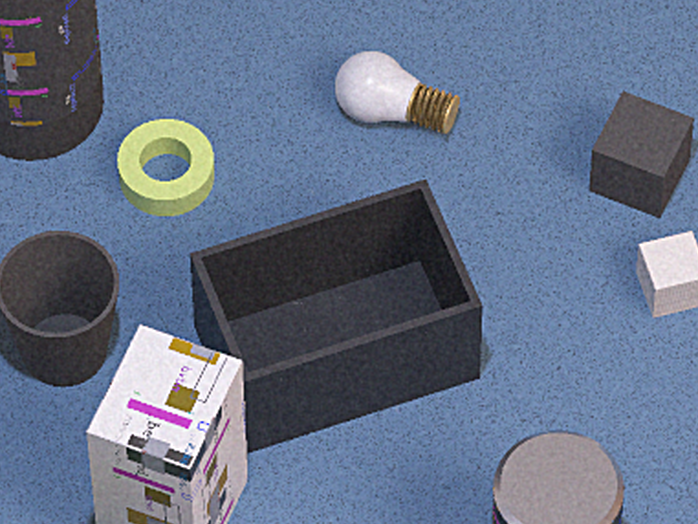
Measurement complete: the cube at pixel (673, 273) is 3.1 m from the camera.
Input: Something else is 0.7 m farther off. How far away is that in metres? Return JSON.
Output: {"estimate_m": 3.8}
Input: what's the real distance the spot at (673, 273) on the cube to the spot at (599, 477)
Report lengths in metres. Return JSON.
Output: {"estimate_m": 0.21}
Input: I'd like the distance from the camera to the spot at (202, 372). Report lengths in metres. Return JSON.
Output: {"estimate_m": 2.93}
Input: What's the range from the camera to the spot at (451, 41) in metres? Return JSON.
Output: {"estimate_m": 3.24}
